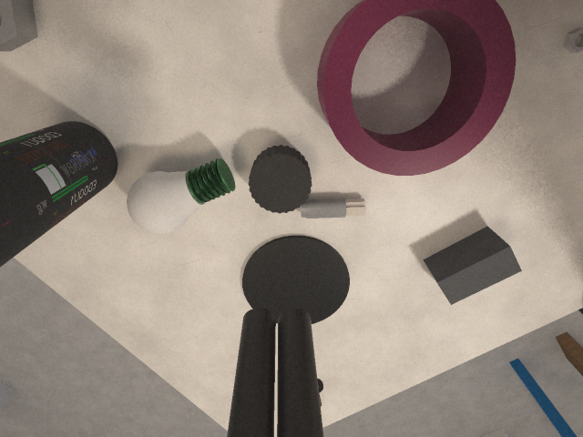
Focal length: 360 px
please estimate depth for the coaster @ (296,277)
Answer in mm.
312
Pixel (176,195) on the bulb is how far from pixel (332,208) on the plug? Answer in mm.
115
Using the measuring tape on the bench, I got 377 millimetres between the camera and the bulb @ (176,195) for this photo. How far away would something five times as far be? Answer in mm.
1885
